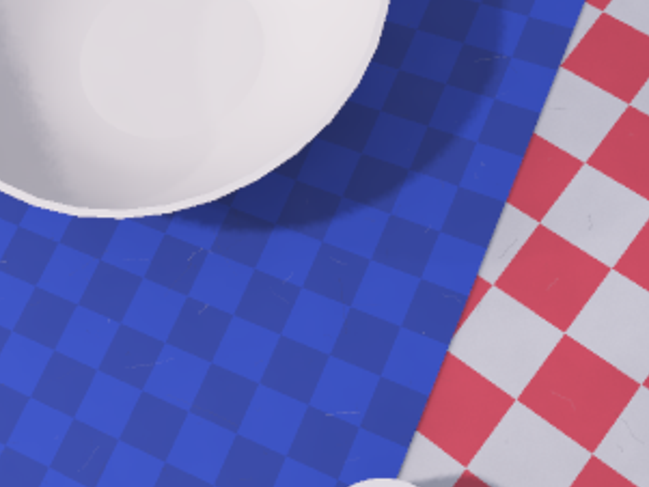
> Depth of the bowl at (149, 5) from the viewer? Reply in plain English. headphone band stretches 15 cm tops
The depth is 41 cm.
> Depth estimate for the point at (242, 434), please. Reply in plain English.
It's about 35 cm away.
